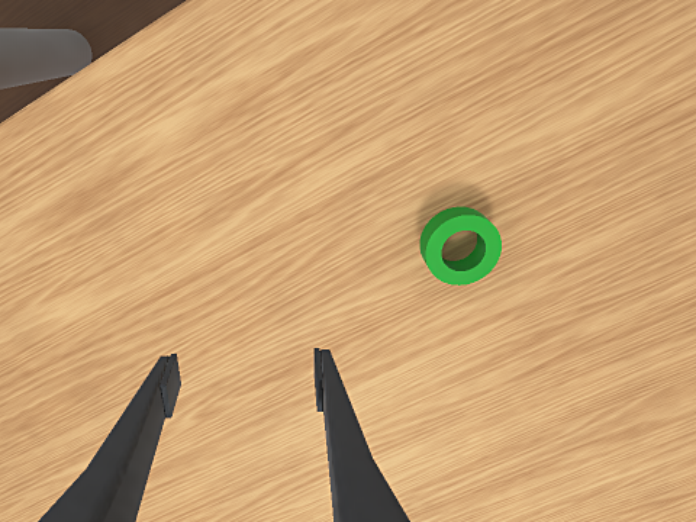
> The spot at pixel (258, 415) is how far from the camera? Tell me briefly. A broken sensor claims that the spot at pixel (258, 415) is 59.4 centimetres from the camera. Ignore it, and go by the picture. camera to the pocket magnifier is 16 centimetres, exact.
That's 44.7 centimetres.
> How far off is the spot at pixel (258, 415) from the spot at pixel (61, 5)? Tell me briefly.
Just about 102.1 centimetres.
